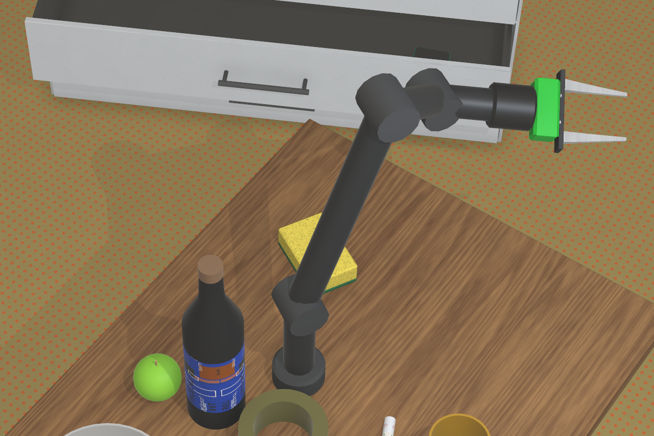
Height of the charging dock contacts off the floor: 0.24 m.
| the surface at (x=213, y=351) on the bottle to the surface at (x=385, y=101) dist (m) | 0.4 |
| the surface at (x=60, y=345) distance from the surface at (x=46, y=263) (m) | 0.19 |
